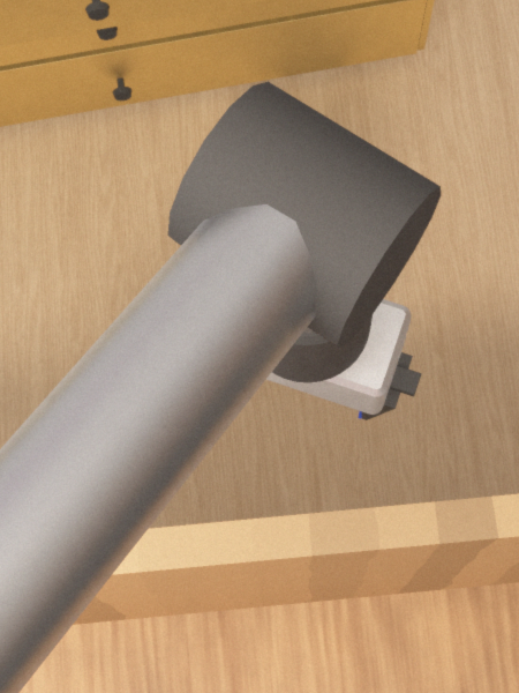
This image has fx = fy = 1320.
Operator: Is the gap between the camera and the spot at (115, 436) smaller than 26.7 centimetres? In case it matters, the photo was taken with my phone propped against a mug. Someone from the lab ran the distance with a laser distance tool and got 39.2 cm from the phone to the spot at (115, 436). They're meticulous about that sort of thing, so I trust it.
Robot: No
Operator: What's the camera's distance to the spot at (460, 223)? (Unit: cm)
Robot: 189.7
